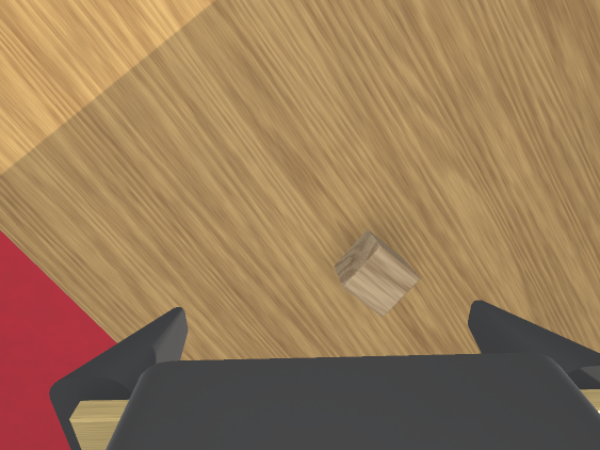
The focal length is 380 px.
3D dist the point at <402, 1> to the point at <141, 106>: 22 cm.
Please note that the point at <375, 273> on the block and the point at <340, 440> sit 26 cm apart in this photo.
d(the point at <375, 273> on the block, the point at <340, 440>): 26 cm.
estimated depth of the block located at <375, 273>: 32 cm.
